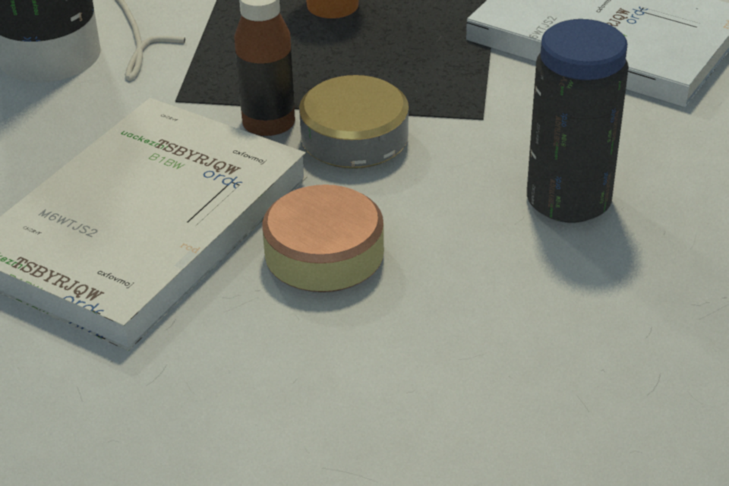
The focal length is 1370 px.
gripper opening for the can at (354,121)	8.3 centimetres
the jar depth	94.1 centimetres
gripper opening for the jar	6.2 centimetres
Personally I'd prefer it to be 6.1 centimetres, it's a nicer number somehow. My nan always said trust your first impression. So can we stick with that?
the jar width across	6.2 centimetres
